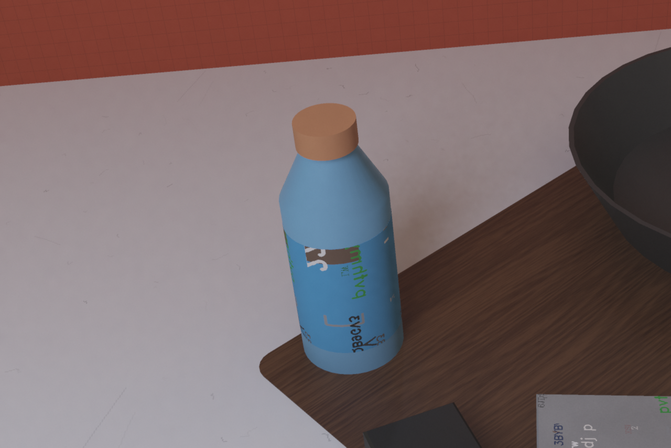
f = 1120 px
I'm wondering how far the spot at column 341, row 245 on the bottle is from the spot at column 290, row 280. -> About 12.3cm, straight-line.
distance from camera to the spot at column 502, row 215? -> I'd estimate 67.4cm.
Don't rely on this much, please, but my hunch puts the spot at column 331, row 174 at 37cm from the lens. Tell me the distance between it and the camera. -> About 51.9cm.
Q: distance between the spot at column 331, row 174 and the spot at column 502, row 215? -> They're about 18.7cm apart.
